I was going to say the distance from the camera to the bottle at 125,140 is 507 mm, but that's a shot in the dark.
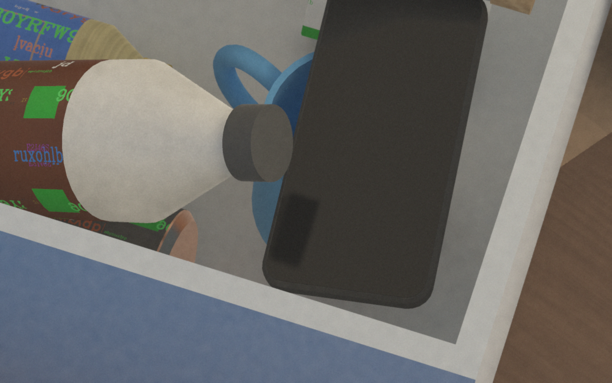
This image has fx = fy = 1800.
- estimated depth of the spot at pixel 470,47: 745 mm
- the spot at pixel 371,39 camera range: 755 mm
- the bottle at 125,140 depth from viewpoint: 695 mm
